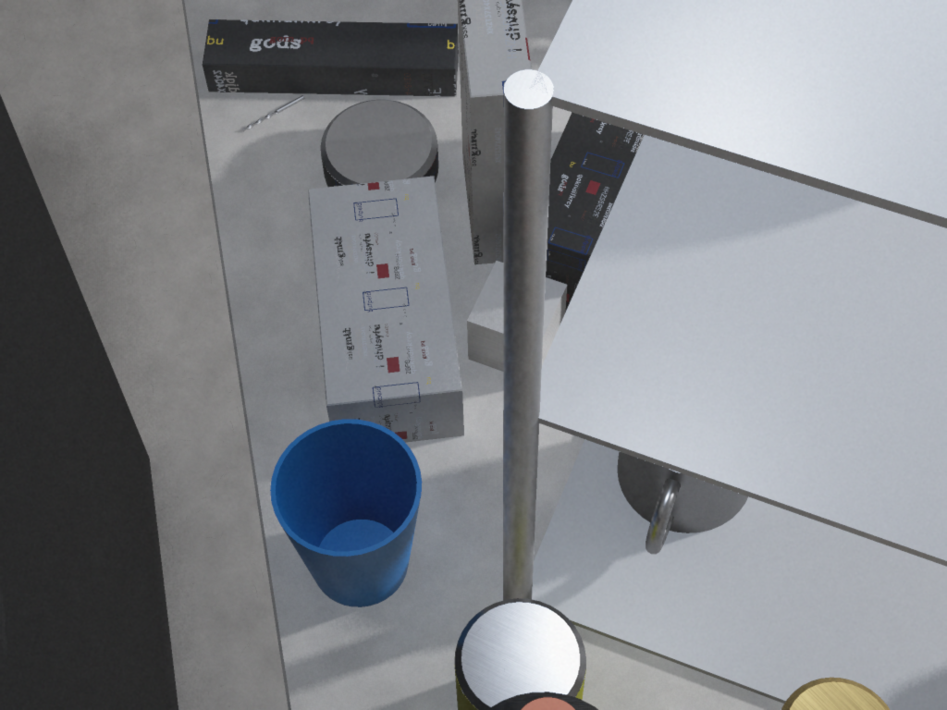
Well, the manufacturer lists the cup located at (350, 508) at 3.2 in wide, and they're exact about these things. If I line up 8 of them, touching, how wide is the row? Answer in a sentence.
That would be 25.6 in.
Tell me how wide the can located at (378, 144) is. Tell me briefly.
3.1 in wide.
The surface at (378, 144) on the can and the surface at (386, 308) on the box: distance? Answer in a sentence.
It comes to 5.9 in.
